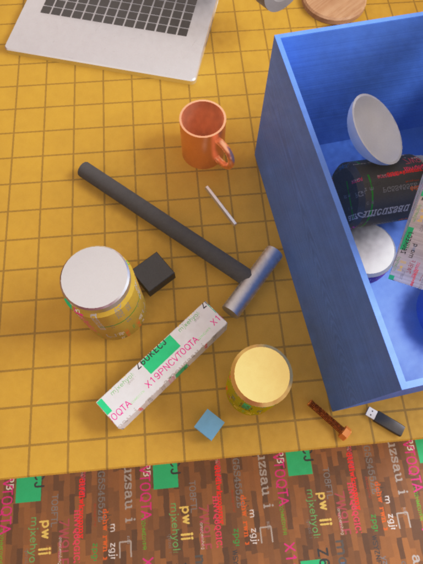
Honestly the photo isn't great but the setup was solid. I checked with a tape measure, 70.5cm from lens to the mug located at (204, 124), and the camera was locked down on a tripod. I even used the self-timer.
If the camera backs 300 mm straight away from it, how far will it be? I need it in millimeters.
It works out to 1005 mm.
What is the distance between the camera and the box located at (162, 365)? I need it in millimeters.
Depth: 563 mm.
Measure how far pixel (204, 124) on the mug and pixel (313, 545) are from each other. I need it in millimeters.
It comes to 1112 mm.
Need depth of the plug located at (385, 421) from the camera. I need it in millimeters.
The camera is 570 mm from the plug located at (385, 421).
